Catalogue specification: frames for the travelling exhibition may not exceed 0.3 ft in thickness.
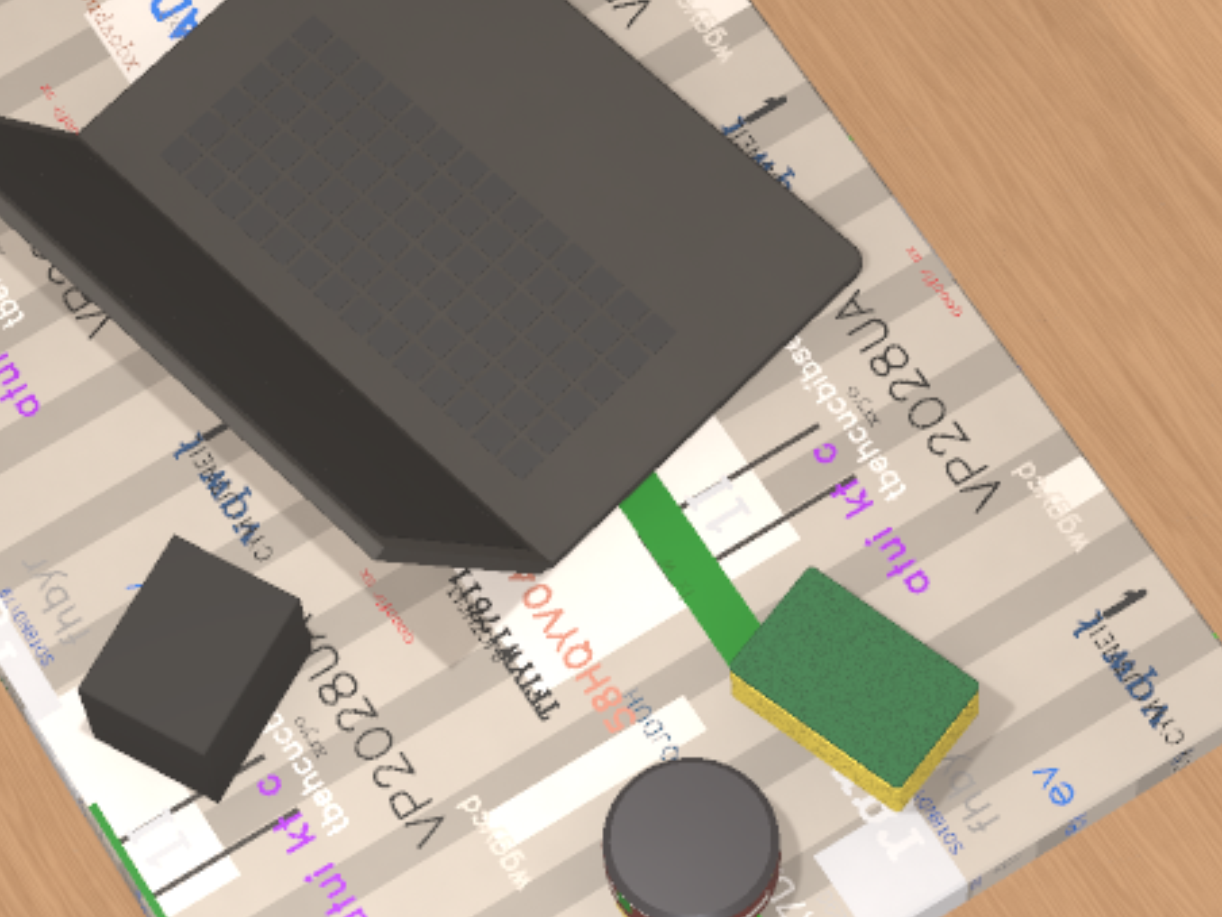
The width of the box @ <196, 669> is 0.3 ft.
